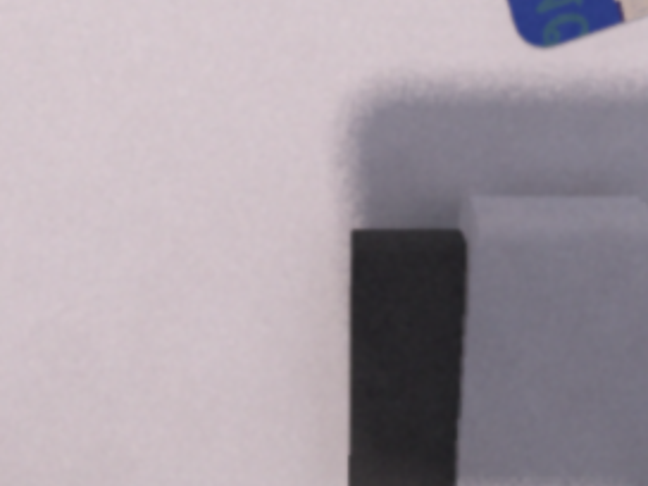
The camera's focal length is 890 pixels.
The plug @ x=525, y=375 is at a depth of 8.8 cm.
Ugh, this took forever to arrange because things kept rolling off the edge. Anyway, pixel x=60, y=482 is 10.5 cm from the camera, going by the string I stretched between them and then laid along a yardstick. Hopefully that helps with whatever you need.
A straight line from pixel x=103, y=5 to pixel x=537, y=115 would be 4.4 cm long.
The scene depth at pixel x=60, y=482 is 10.5 cm.
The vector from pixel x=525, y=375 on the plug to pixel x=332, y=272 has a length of 2.3 cm.
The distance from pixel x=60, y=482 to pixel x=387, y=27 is 6.5 cm.
